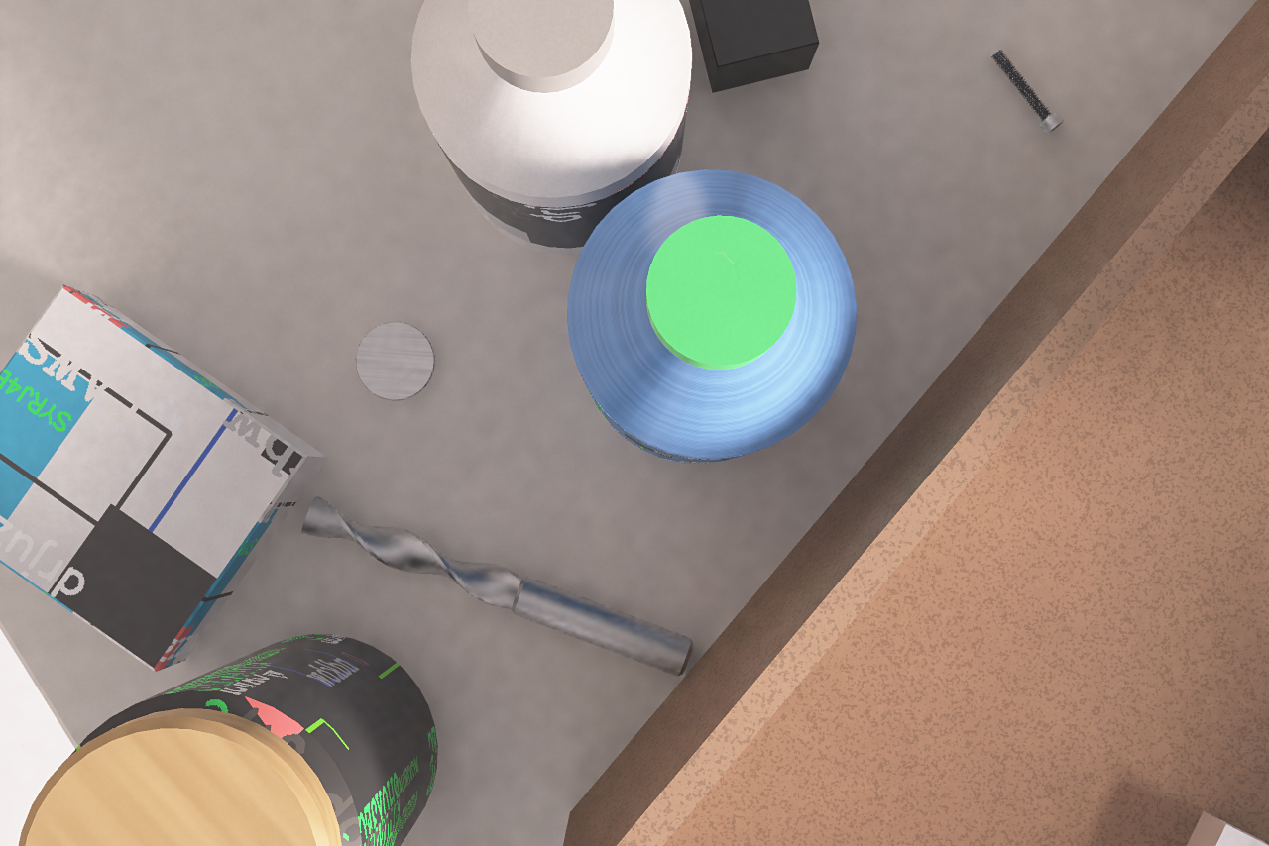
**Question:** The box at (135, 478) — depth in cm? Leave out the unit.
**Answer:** 43

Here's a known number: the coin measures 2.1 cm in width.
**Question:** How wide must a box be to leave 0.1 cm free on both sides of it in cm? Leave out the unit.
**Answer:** 2.3

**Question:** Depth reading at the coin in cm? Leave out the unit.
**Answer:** 42.9

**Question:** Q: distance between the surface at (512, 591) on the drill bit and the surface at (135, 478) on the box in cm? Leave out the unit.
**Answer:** 10

